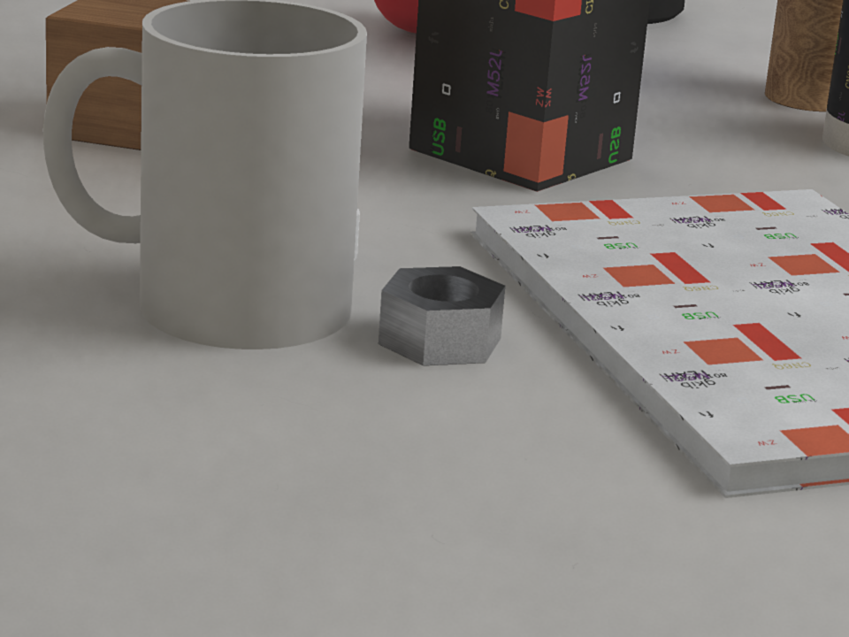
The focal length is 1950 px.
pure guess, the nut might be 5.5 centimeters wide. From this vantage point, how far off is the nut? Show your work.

Real size ≈ 4.2 cm
Edge pixels: (381, 312), (501, 320)
Apparent size = √((501 − 381)² + (320 − 312)²) = 120 px
Depth = focal length × real size ÷ apparent size = 1950 × 4.2 ÷ 120 = 68.2 cm
